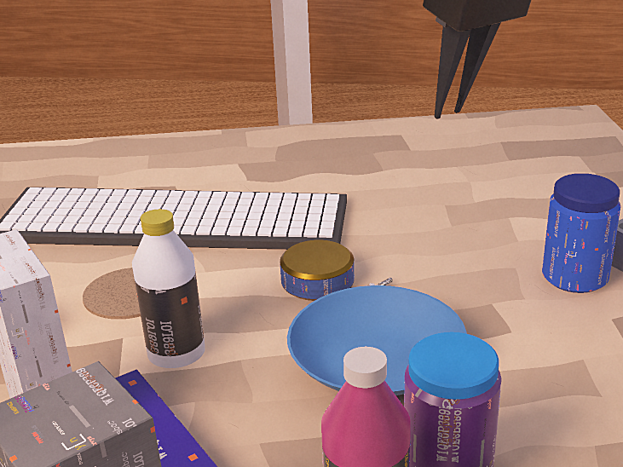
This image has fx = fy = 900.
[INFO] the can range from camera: 40 in
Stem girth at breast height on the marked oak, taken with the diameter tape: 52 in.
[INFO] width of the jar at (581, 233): 3 in
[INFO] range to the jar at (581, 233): 39 in
